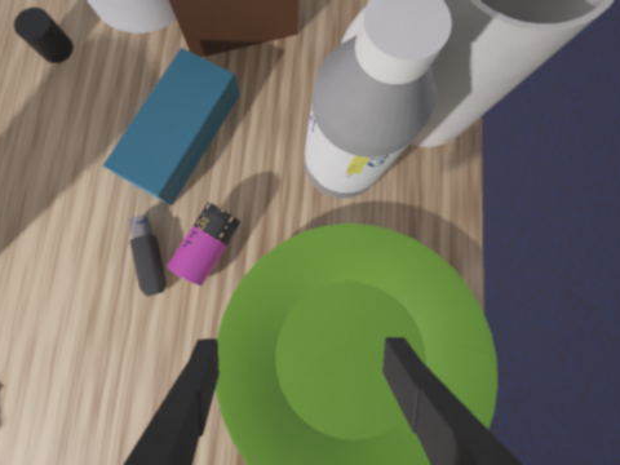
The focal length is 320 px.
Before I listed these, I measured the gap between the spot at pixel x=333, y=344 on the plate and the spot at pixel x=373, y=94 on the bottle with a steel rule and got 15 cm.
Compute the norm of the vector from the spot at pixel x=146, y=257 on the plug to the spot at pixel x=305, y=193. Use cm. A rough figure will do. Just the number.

11

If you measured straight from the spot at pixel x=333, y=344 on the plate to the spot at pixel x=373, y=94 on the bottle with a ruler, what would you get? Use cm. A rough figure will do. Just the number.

15

